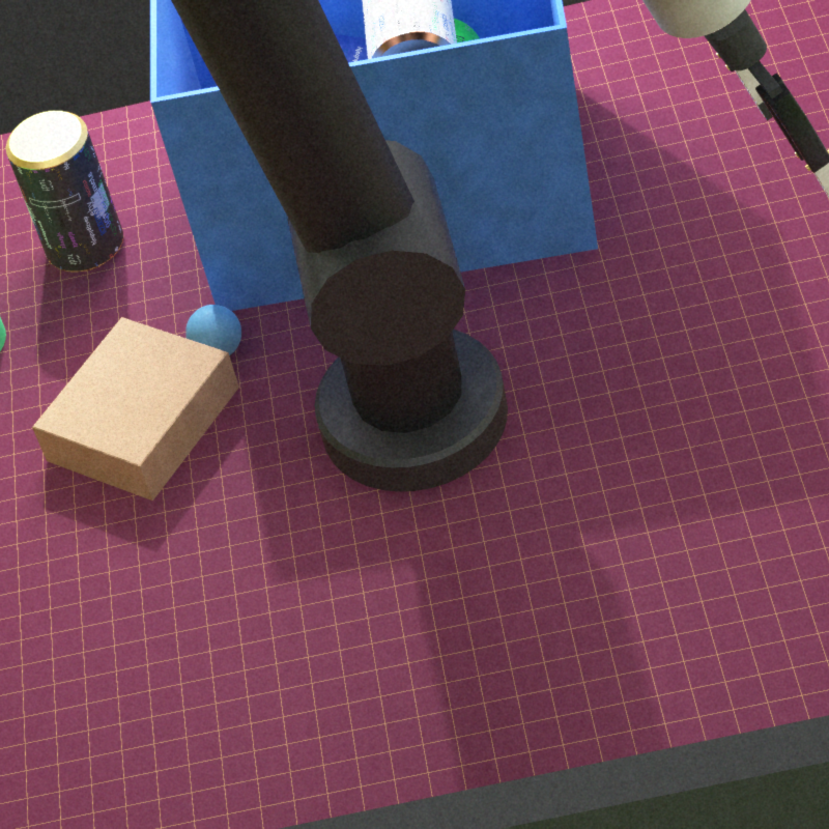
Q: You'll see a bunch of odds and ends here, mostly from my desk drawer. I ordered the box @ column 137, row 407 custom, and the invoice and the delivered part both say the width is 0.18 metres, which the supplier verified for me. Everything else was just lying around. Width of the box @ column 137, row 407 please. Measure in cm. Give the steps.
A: Actual size: about 18.0 cm (as stated)
No estimate is needed, so the answer is 18.0 cm.
